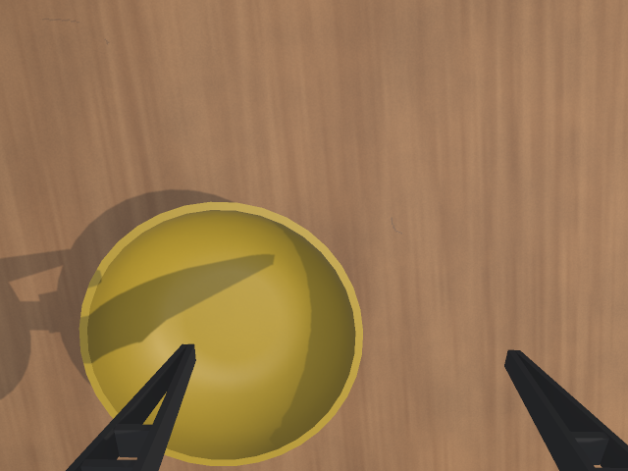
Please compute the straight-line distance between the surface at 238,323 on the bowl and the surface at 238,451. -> Somewhere around 5.3 centimeters.
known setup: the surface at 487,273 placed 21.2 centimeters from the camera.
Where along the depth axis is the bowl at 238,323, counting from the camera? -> Depth: 20.6 centimeters.
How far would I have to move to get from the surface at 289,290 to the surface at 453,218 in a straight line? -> 8 centimeters
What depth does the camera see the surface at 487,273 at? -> 21.2 centimeters.
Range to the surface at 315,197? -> 20.1 centimeters from the camera.
